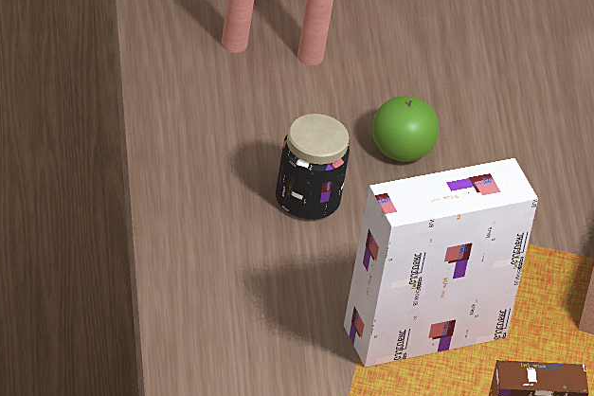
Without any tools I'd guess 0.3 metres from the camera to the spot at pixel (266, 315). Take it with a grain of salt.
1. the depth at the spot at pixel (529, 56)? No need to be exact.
4.4 metres
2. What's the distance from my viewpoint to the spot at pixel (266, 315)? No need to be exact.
4 metres
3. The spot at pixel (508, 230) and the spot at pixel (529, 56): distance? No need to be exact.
0.5 metres
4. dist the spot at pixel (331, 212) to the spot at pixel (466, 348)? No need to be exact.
0.2 metres
